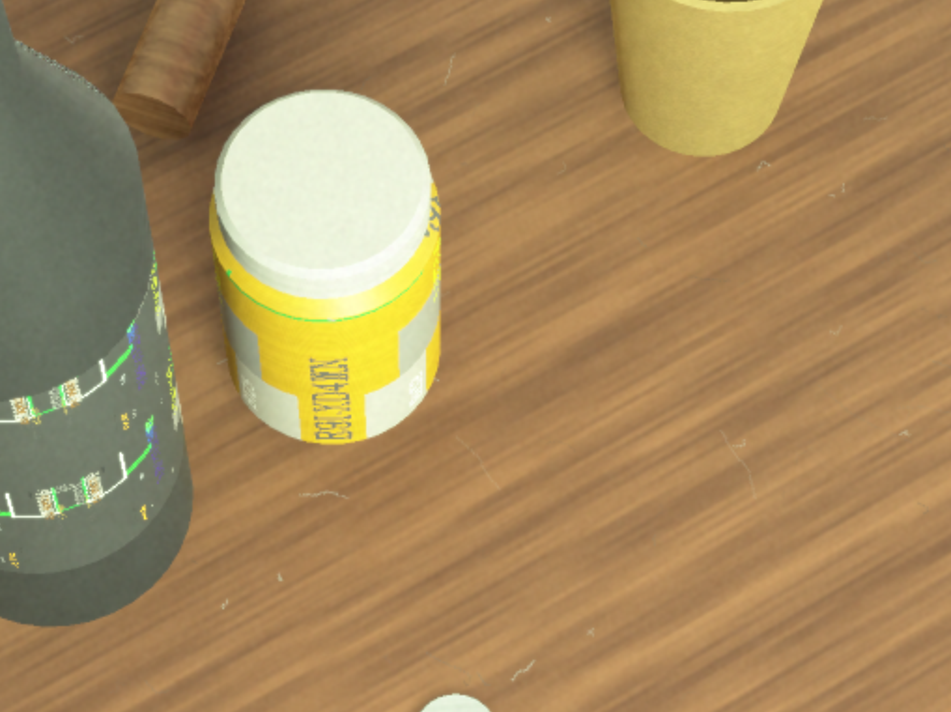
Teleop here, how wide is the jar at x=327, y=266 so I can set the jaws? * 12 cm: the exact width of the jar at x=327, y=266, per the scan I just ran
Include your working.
Real span: about 12.0 cm (given)
Answer: 12.0 cm
